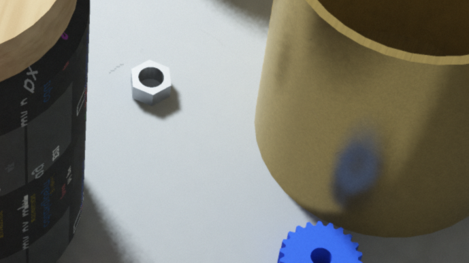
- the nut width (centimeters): 1.3
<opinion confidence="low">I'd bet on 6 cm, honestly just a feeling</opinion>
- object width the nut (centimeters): 1.3
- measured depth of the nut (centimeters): 58.9
